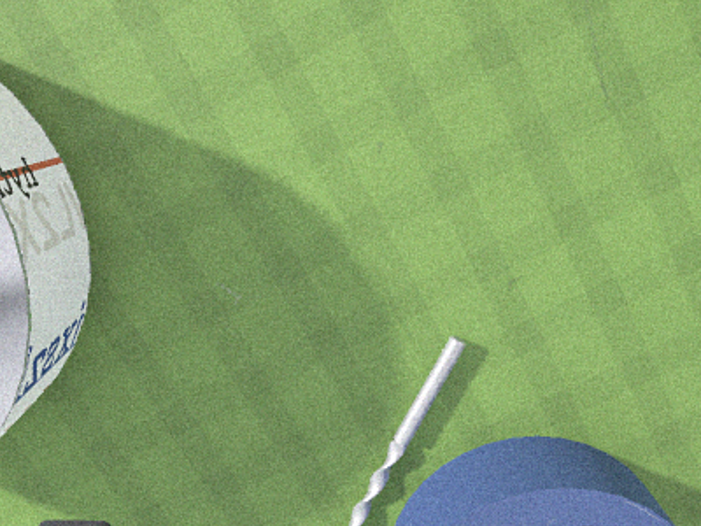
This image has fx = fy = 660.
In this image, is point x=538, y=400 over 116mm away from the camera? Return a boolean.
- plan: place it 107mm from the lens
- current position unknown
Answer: true
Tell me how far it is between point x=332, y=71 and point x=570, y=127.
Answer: 46mm
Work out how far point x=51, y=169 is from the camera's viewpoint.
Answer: 115mm
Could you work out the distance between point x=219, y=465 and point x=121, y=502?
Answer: 24mm
